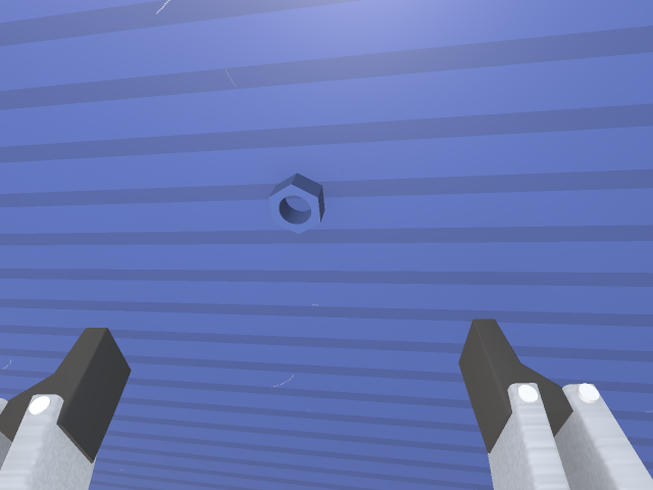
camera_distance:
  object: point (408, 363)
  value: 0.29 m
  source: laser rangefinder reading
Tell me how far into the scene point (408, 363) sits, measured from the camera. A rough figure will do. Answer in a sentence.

The camera is 0.29 m from point (408, 363).

